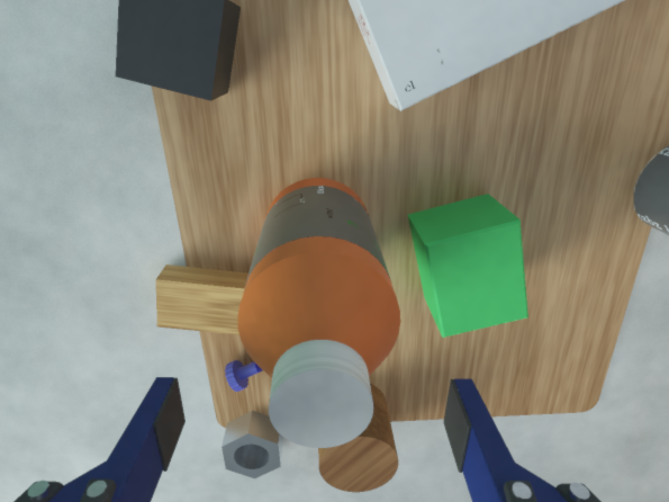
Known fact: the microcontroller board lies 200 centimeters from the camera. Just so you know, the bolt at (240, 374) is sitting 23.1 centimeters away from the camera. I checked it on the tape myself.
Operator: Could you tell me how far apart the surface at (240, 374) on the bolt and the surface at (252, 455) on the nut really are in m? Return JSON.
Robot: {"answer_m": 0.067}
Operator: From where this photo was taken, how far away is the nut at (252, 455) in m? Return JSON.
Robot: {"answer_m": 0.263}
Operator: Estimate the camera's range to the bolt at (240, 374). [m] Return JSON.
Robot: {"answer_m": 0.231}
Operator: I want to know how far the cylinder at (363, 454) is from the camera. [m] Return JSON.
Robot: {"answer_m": 0.22}
